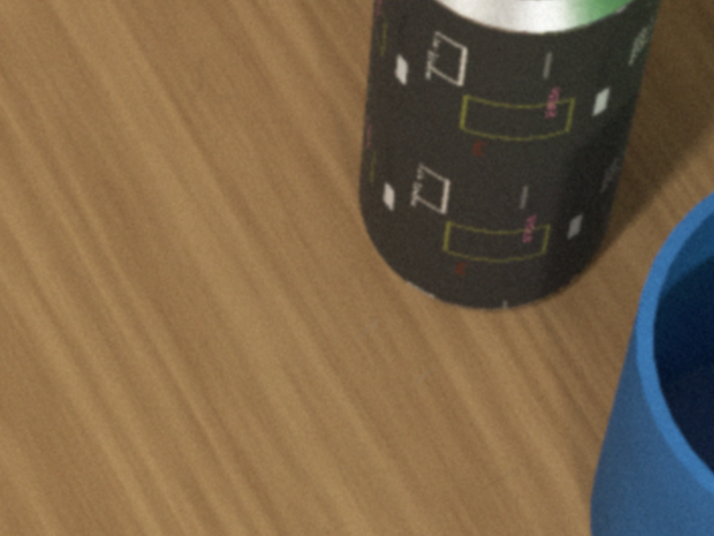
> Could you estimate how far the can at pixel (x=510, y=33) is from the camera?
roughly 0.671 meters
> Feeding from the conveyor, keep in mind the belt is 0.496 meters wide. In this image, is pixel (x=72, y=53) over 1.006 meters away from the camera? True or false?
false
